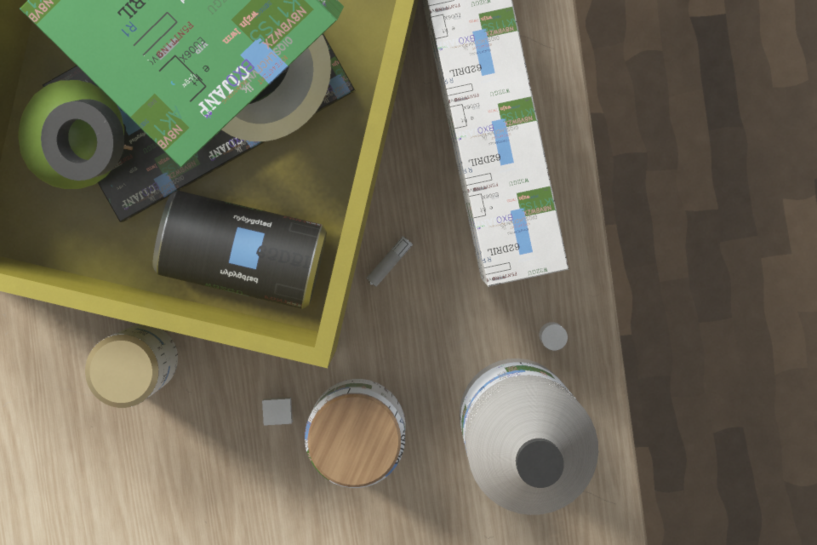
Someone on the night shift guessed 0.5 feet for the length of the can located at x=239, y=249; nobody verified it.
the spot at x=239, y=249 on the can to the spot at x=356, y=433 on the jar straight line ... 0.5 feet
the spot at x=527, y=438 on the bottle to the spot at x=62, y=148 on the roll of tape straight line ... 1.4 feet
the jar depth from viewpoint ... 5 feet
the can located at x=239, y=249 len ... 0.4 feet
